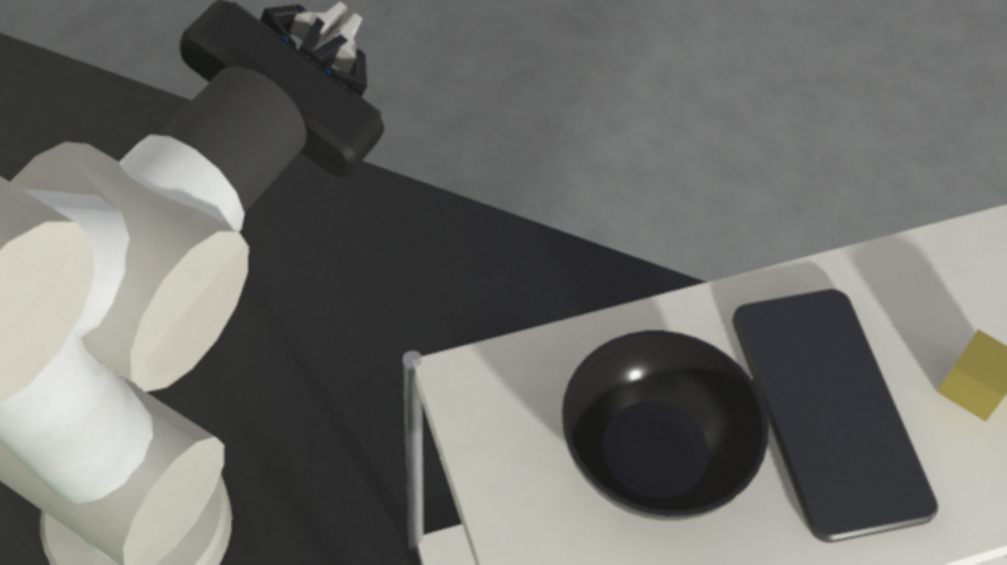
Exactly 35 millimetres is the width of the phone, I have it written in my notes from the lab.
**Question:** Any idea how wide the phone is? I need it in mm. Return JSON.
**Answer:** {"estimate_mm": 35}

